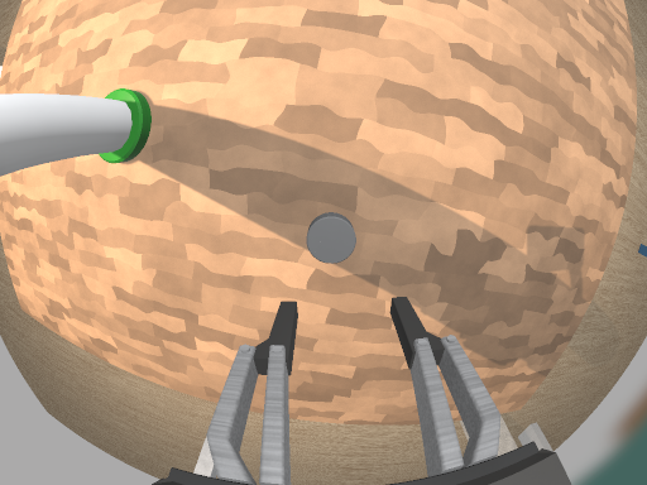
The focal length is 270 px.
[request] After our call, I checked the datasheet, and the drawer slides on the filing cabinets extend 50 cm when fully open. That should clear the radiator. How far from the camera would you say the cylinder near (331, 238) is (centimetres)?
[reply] About 25.8 centimetres.
